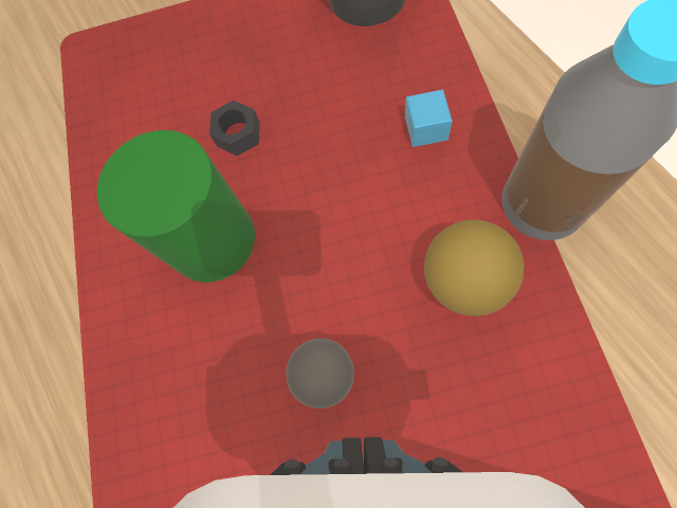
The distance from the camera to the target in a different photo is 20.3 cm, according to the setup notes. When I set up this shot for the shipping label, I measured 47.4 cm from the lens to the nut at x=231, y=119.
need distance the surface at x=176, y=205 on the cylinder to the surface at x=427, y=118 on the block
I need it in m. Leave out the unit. 0.23
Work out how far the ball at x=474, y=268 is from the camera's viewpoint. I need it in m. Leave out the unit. 0.339
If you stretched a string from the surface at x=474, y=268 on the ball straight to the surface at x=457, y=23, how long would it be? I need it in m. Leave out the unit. 0.294
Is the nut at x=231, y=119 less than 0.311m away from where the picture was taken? no
